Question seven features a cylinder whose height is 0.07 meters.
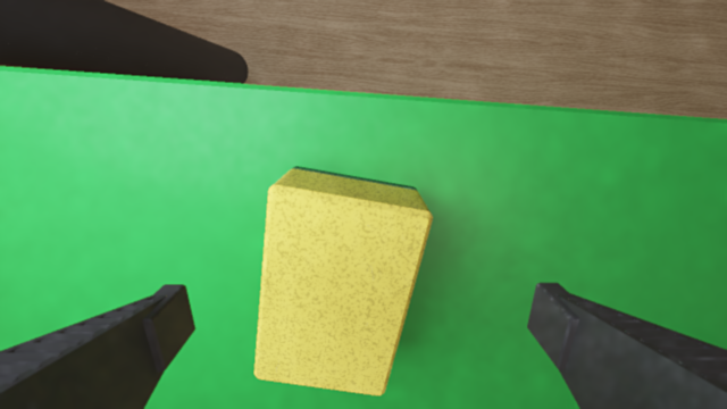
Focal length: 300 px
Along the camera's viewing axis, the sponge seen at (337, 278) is 0.13 meters out.
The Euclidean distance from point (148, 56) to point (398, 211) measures 0.48 meters.
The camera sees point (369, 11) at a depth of 0.71 meters.
